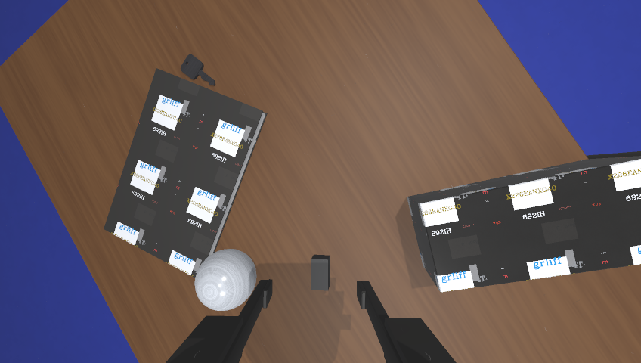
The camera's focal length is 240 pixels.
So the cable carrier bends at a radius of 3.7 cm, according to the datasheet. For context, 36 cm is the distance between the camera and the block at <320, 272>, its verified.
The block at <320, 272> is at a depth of 36 cm.
